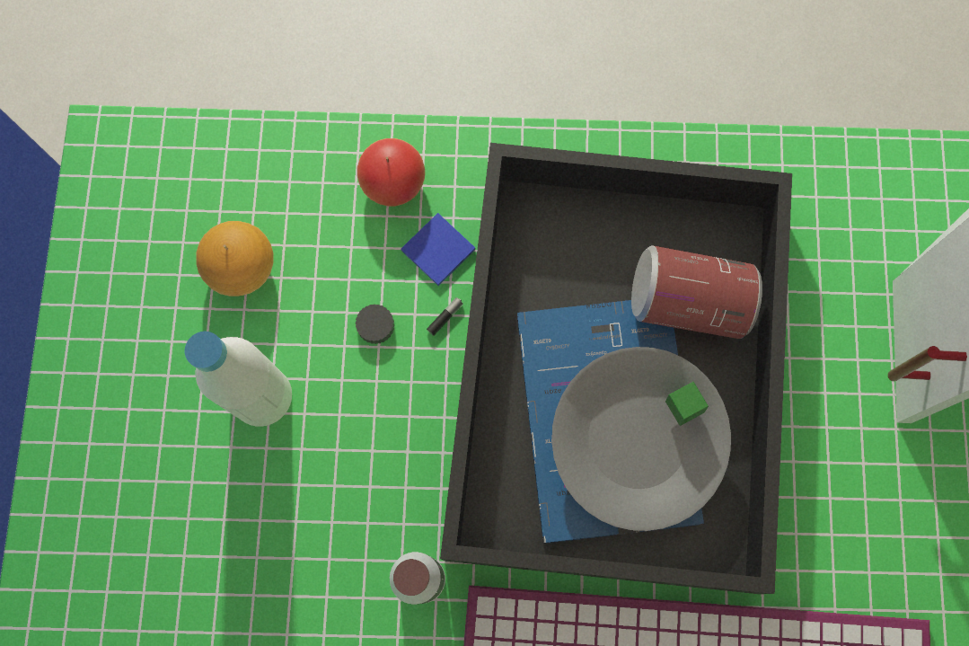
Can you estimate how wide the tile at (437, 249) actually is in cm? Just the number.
5.5
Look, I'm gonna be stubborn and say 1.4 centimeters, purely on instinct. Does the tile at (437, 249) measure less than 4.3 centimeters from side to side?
no
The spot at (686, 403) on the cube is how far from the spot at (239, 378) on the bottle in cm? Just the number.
40.4
